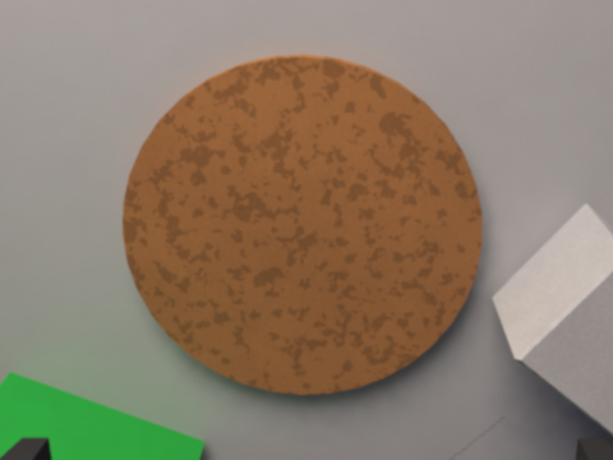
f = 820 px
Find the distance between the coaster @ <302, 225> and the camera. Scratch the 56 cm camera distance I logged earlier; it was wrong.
Roughly 19.6 cm.
